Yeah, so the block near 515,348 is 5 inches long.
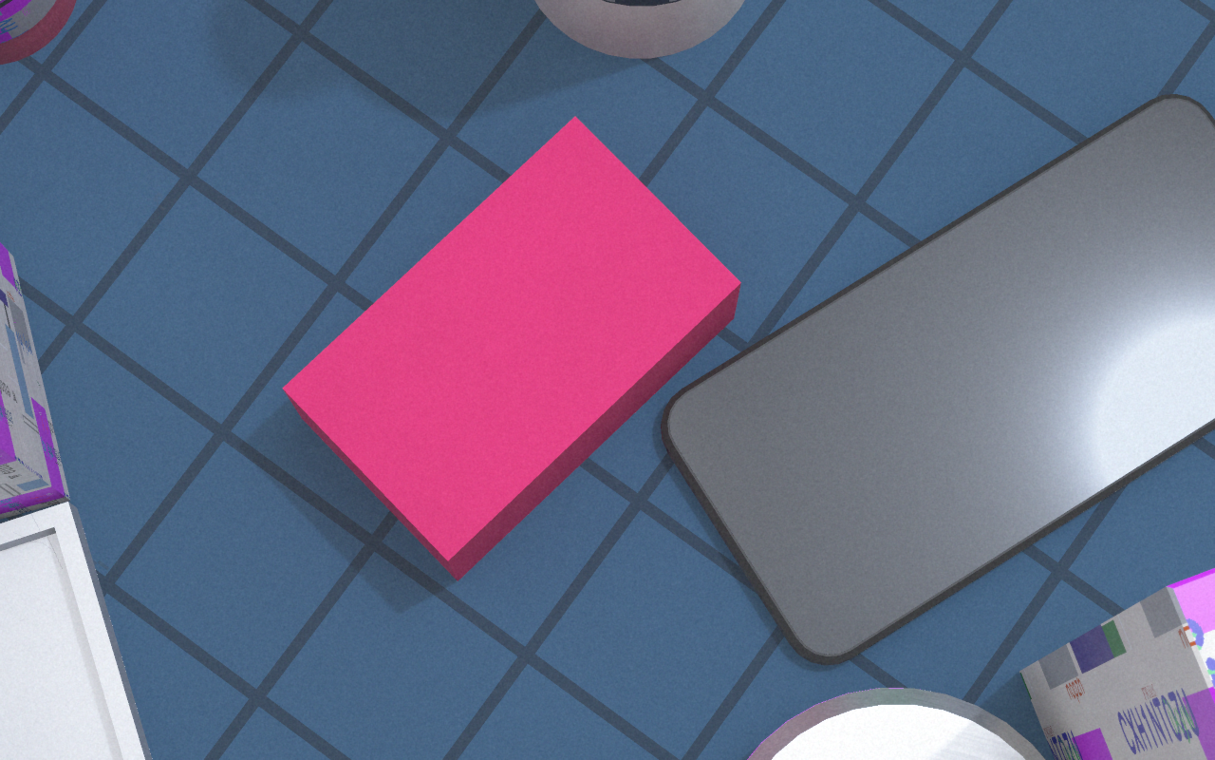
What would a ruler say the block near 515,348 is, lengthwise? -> 5 inches
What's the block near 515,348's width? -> 3 inches
